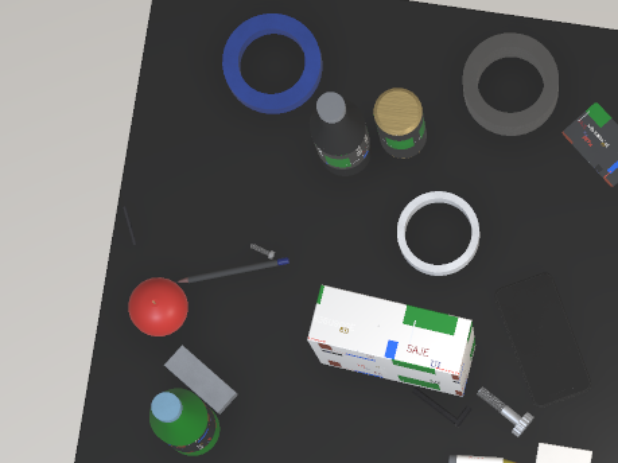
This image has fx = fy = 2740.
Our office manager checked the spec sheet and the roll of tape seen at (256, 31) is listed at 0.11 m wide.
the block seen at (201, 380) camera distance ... 3.02 m
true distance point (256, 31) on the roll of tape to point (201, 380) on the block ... 0.4 m
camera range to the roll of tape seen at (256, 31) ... 3.07 m
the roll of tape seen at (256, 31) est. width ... 0.11 m
